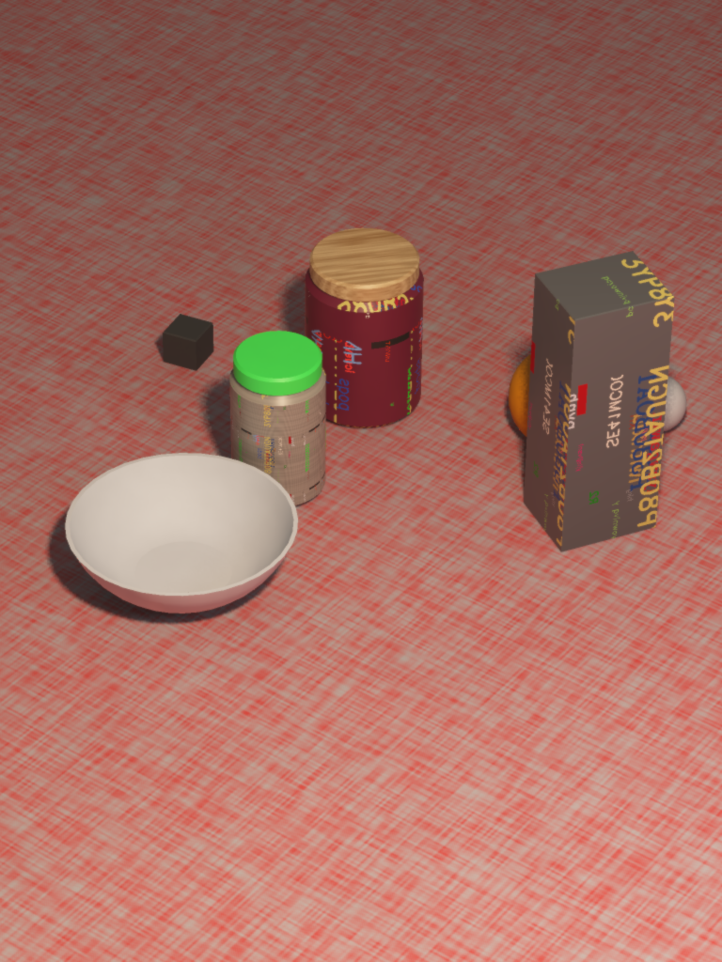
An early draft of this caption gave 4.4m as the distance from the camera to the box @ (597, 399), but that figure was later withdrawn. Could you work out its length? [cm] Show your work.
Distance: about 217.2 cm
Edges: (591, 543), (606, 257)
Size in the image = sqrt((606 - 591)^2 + (543 - 257)^2) = 286 px
Focal length: about 3130 px
Real size = distance * size in the image / focal length = 217.2 * 286 / 3130 = 19.8 cm
